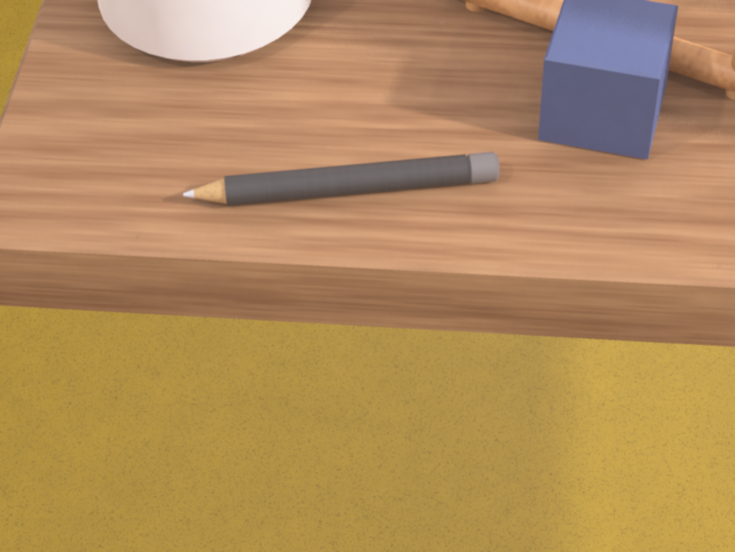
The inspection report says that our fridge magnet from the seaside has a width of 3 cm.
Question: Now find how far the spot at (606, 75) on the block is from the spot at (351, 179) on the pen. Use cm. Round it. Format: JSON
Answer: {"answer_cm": 8}

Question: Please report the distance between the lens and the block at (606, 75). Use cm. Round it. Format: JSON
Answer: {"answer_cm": 45}

